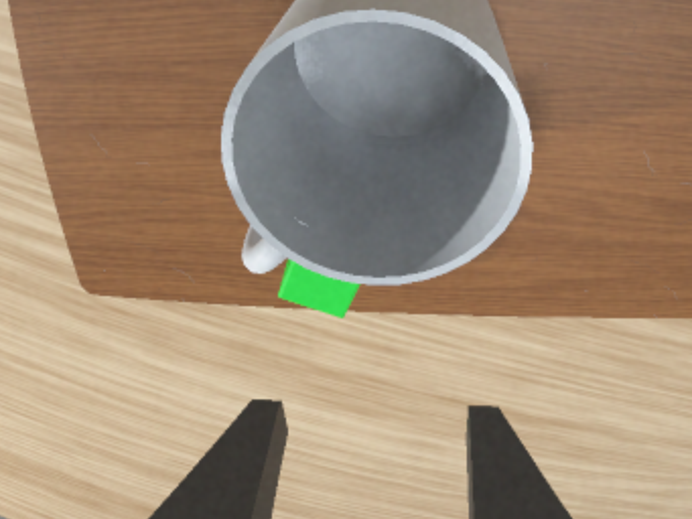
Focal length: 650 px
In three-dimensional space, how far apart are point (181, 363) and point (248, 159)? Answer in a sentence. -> The segment joining point (181, 363) and point (248, 159) has a length of 219mm.
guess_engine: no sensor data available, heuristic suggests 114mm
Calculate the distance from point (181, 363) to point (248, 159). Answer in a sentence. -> In the real scene, point (181, 363) and point (248, 159) are separated by 219mm, point to point.
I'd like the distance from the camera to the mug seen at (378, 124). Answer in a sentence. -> The depth at the mug seen at (378, 124) is 263mm.
